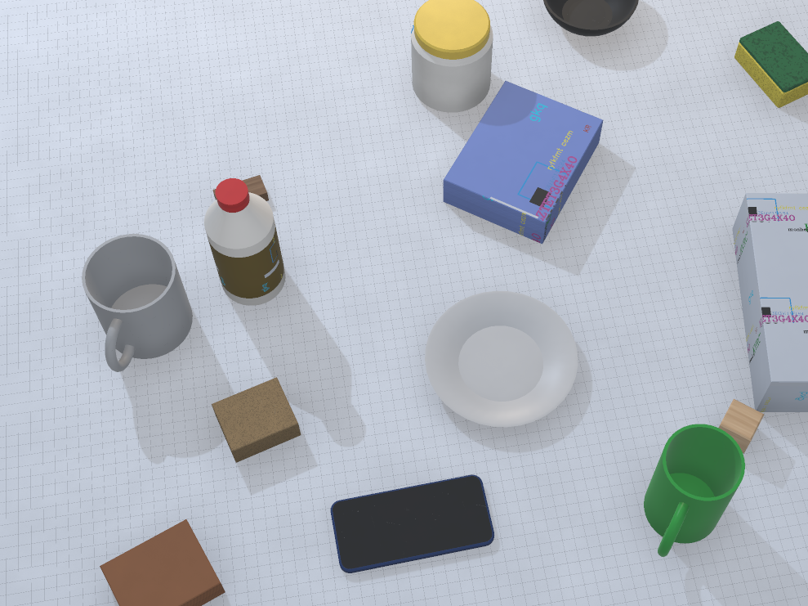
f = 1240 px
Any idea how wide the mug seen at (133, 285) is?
8.4 centimeters

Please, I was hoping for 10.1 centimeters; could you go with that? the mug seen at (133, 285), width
8.4 centimeters

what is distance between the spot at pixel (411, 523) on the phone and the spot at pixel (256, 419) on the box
17.7 centimeters

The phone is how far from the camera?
115 centimeters

